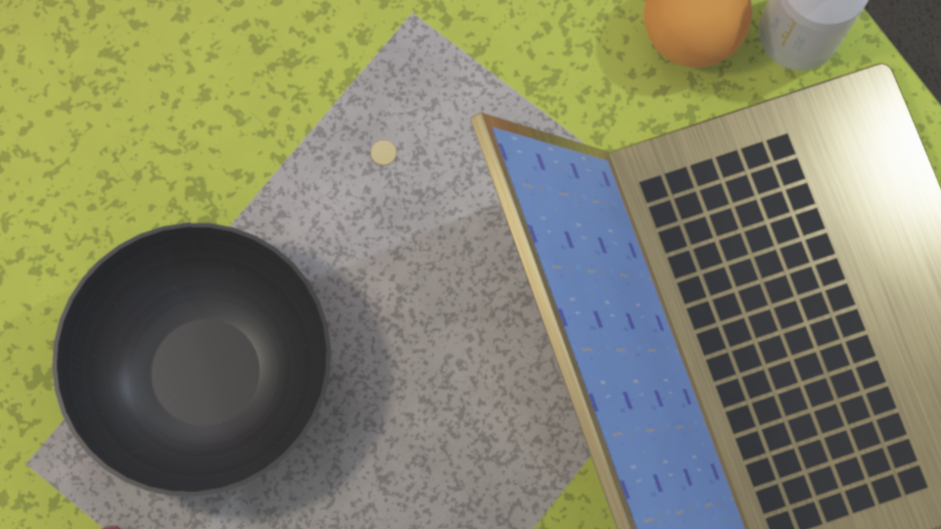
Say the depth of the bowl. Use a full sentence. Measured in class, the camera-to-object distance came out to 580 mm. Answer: The range from the camera to the bowl is 580 mm.
